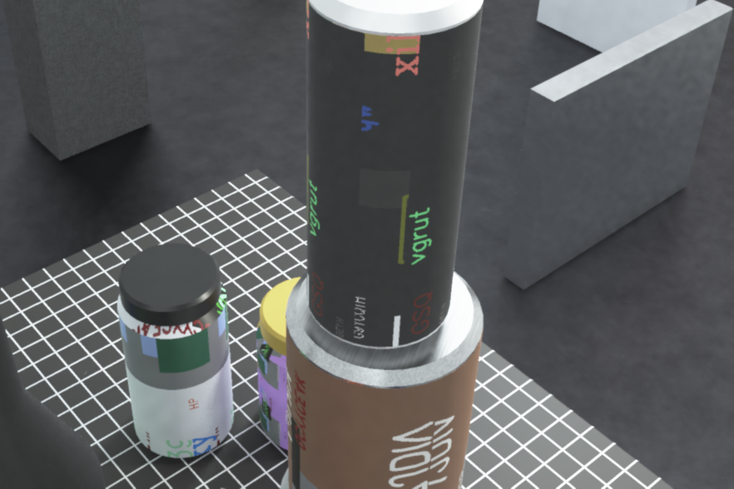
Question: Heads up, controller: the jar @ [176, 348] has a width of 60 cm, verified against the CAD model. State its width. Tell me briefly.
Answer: It looks closer to 60 mm, so I'd double-check that 60 cm.

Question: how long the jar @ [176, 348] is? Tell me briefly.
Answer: Around 133 mm long.

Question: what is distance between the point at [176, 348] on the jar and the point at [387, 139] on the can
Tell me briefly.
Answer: Approximately 306 mm.

